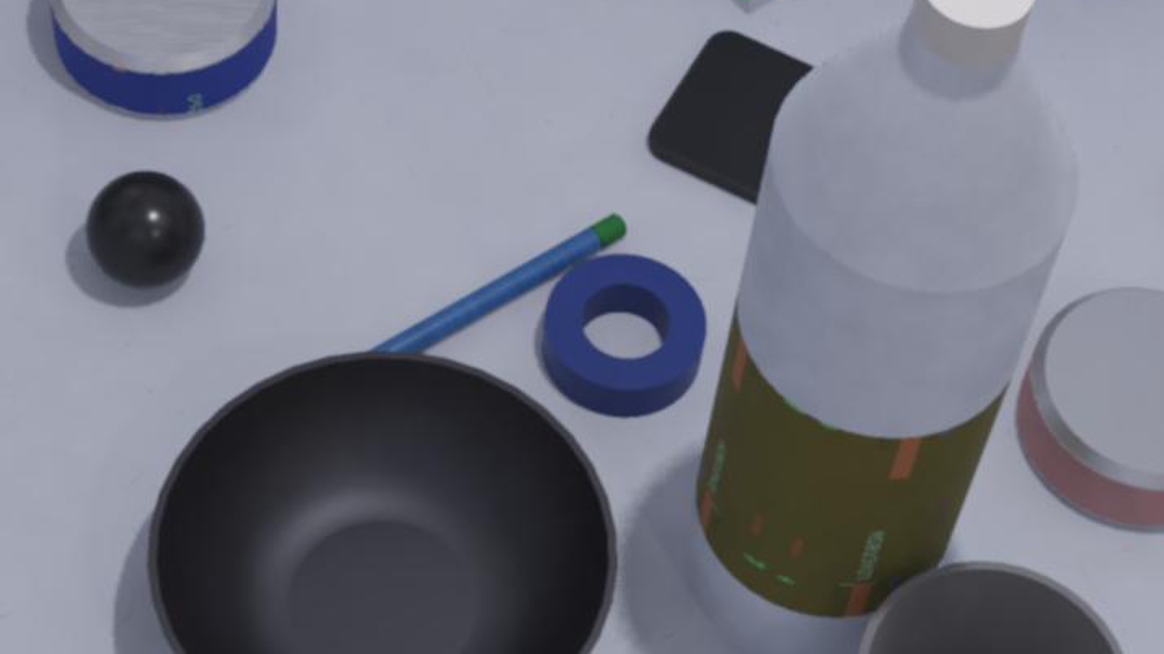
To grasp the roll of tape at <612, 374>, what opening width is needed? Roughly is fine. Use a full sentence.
Width-wise, the roll of tape at <612, 374> comes in at 0.06 m.
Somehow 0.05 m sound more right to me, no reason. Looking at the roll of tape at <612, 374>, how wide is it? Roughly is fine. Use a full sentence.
Width-wise, the roll of tape at <612, 374> comes in at 0.06 m.
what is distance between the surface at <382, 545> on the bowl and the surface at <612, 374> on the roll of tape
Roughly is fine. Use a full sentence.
The surface at <382, 545> on the bowl and the surface at <612, 374> on the roll of tape are 0.1 m apart.
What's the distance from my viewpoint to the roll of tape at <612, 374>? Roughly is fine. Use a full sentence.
The camera is separated from the roll of tape at <612, 374> by 0.99 m.
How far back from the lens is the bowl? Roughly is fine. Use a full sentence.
The range from the camera to the bowl is 0.96 m.
